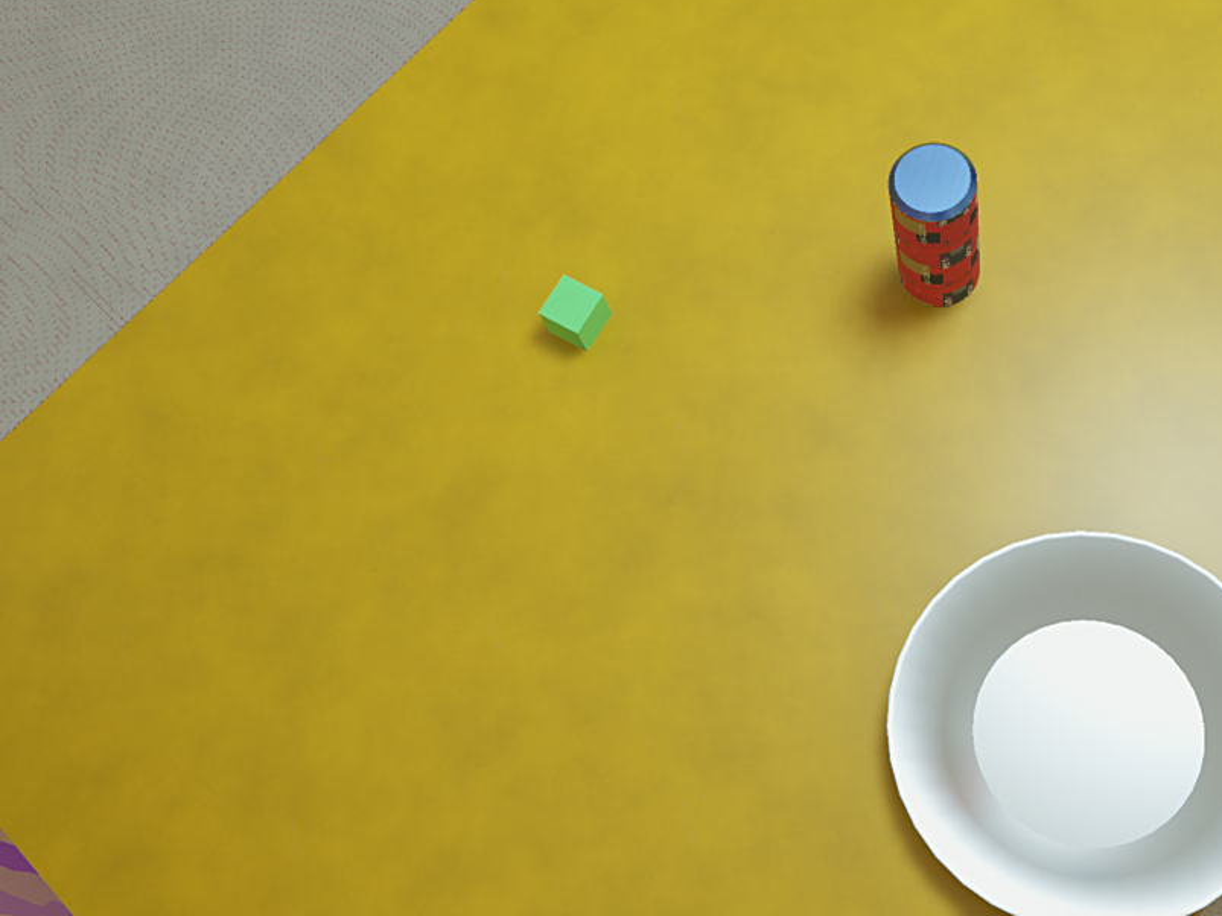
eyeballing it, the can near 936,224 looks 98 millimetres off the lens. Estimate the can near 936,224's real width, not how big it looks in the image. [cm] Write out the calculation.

Depth ~ 111.9 cm
Edge pixels: (893, 226), (977, 223)
Span in the image = sqrt((977 - 893)**2 + (226 - 223)**2) = 84 px
Focal length ~ 1850 px
Physical span = depth * span in the image / focal length = 111.9 * 84 / 1850 = 5.1 cm
